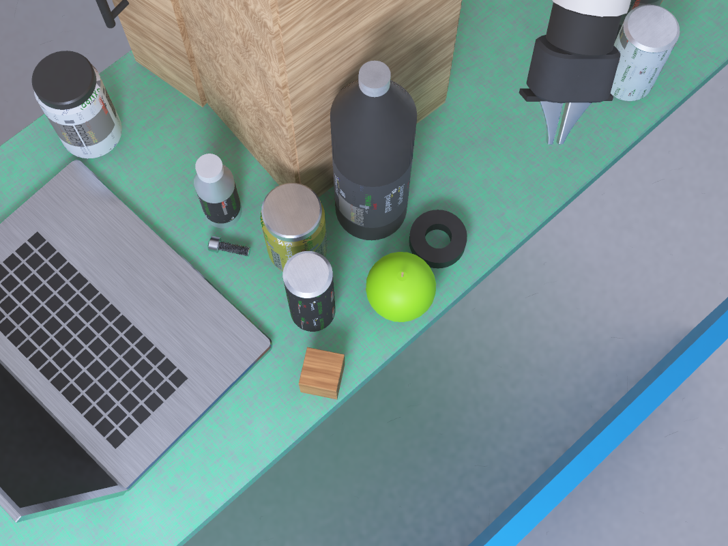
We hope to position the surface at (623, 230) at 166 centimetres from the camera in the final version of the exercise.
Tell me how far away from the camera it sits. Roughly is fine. 217 centimetres from the camera.
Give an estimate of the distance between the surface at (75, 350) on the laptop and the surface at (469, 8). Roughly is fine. Straight line: 67 centimetres.
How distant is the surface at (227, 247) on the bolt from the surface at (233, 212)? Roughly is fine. Approximately 4 centimetres.
